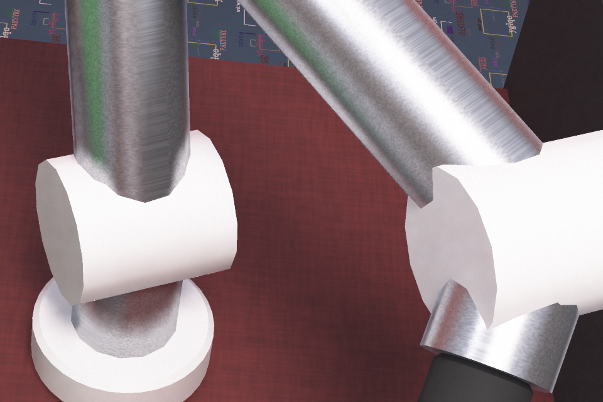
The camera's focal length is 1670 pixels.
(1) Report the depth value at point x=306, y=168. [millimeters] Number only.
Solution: 1234
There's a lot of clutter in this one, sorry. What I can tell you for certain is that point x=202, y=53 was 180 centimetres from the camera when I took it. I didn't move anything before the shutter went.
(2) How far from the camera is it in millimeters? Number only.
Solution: 1800
